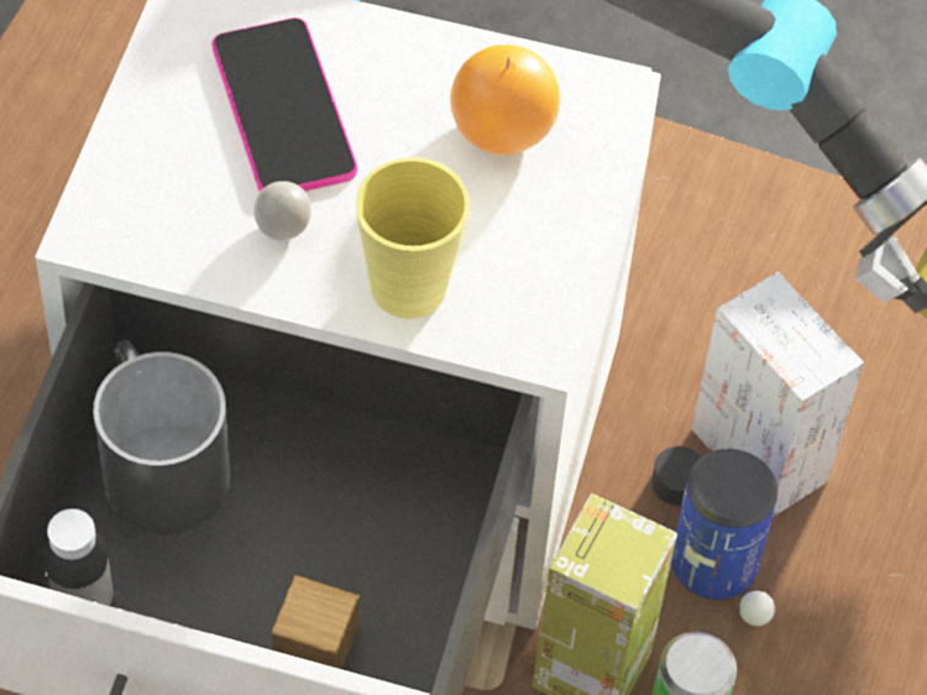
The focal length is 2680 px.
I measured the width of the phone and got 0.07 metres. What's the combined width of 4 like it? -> 0.28 metres.
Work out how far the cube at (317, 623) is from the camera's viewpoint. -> 1.75 metres.
